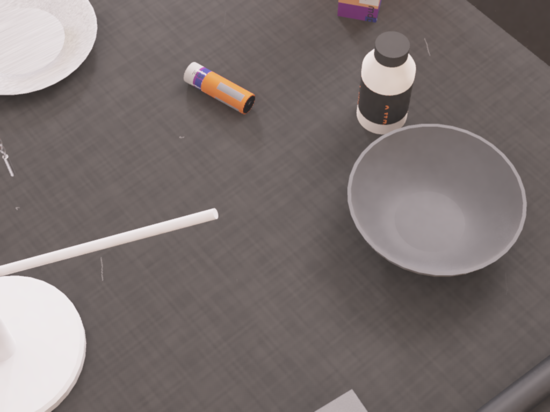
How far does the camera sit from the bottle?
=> 827 mm
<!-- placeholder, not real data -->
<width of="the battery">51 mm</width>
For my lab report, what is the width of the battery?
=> 20 mm
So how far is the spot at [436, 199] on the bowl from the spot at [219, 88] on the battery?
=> 229 mm
